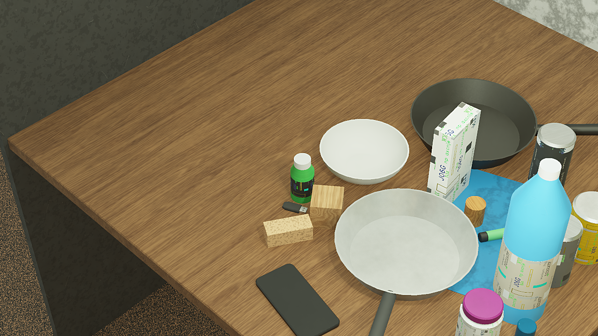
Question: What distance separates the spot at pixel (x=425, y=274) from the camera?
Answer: 1.64 m

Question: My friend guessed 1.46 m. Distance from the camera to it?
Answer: 1.64 m

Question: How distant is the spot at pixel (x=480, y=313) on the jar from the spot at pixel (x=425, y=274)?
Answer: 0.23 m

